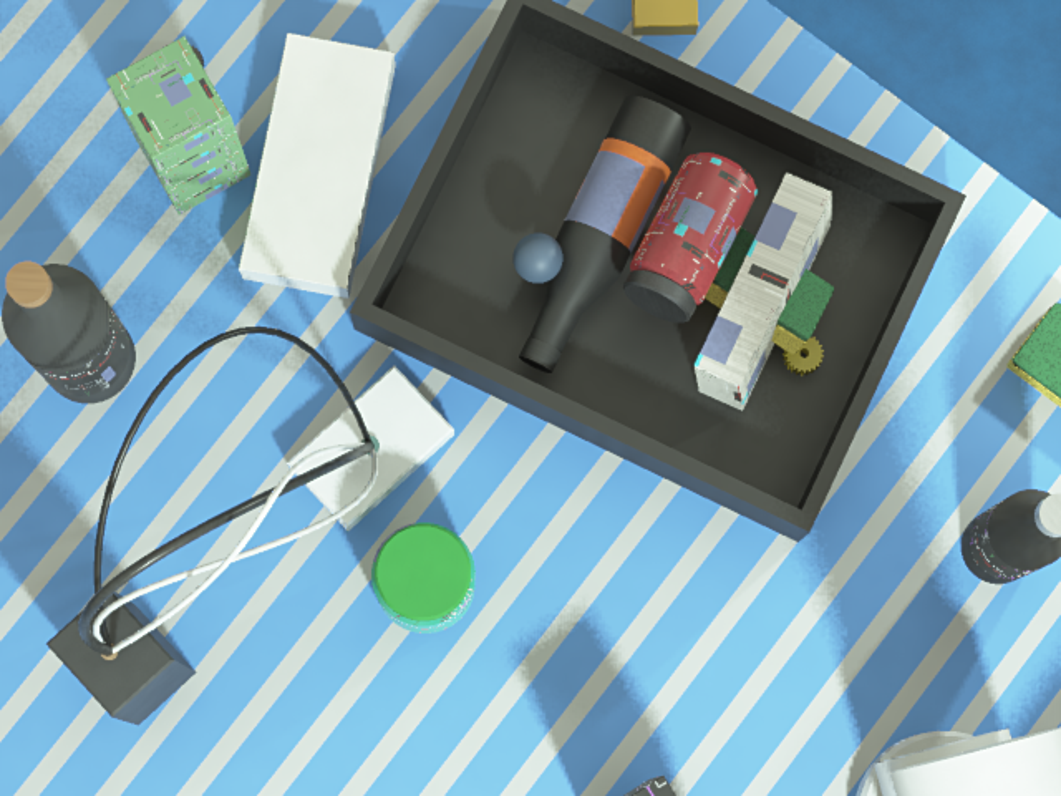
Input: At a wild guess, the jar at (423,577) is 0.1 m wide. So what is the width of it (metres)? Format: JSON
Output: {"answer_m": 0.08}
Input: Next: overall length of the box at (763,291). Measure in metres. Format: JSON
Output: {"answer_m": 0.19}
